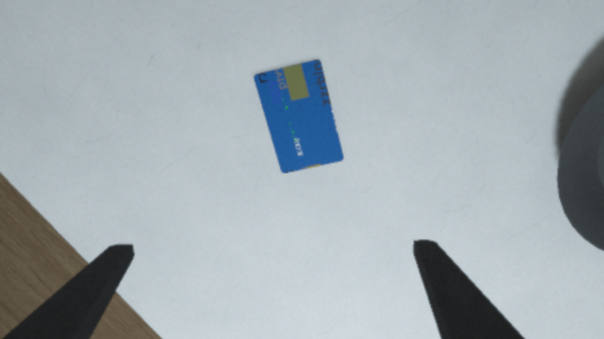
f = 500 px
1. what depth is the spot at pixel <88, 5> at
Roughly 37.7 centimetres.
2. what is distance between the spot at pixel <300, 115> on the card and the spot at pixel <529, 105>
Roughly 18.1 centimetres.
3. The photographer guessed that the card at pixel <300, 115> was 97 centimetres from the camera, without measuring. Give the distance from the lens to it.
Roughly 40.1 centimetres.
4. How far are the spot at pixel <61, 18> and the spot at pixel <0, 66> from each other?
Roughly 6.6 centimetres.
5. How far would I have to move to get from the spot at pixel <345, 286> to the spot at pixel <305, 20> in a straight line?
Roughly 24 centimetres.
